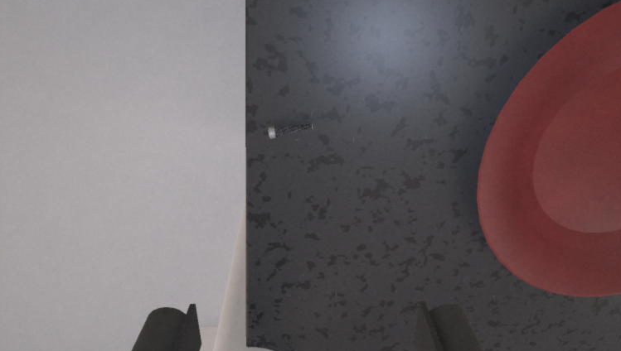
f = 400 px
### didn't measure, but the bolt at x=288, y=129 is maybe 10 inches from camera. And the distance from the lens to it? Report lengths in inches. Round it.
roughly 12 inches

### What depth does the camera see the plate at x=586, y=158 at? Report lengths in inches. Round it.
roughly 13 inches

